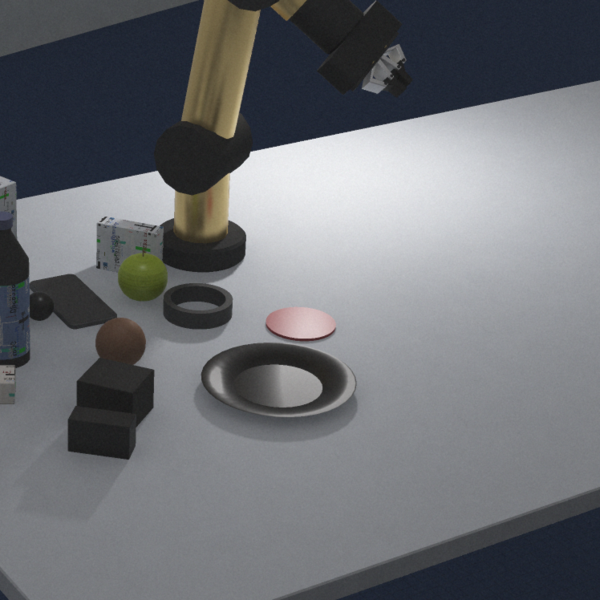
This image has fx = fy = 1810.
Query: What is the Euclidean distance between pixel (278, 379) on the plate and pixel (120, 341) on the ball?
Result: Close to 0.21 m.
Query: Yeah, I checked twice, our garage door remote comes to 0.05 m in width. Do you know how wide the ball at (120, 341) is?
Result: My estimate is 0.06 m.
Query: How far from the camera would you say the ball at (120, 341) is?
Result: Around 2.31 m.
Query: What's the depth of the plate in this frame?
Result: Depth: 2.32 m.
